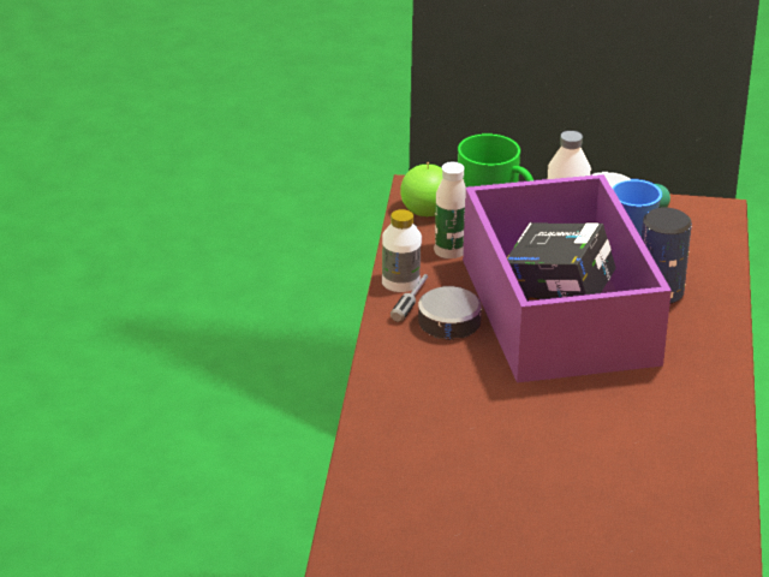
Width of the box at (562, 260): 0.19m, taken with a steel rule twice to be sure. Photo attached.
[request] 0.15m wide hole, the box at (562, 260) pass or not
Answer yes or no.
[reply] no
